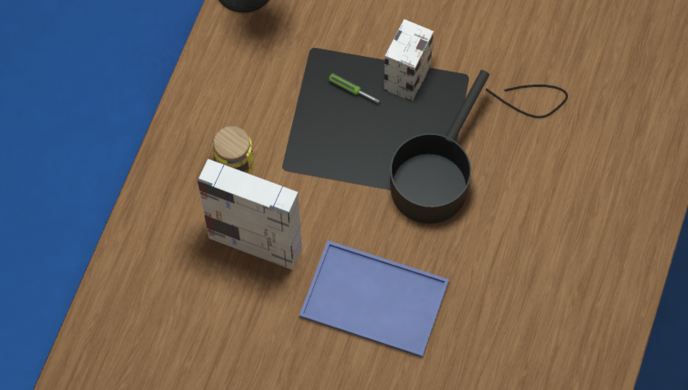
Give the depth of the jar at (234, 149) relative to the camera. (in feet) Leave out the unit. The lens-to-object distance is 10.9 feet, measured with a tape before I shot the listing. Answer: 10.9
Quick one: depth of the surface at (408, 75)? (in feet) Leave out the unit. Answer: 11.1
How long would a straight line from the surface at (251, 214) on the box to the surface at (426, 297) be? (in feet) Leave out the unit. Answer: 1.3
